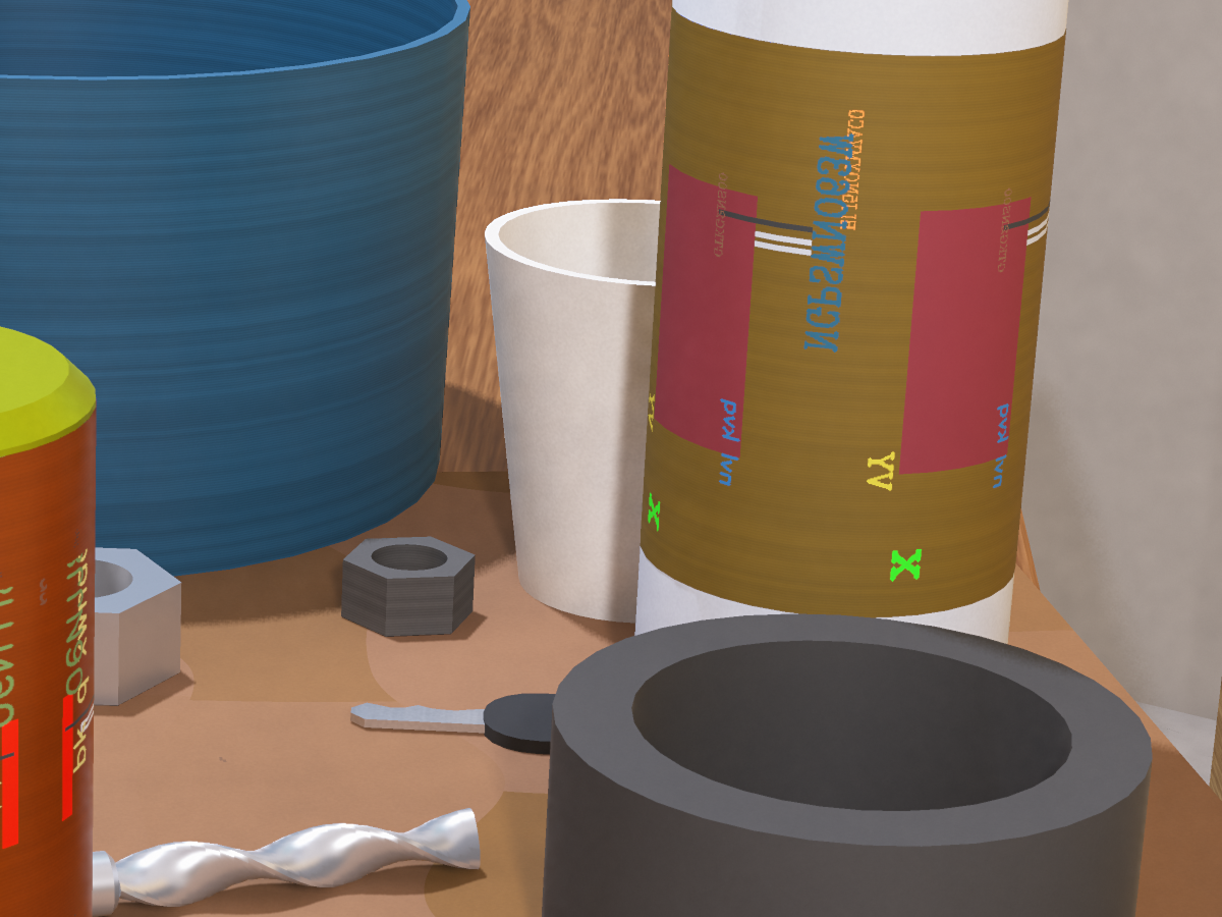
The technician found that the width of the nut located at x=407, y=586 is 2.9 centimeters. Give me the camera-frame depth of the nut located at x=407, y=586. 77.4 centimeters
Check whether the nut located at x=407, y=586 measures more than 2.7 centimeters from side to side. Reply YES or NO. YES
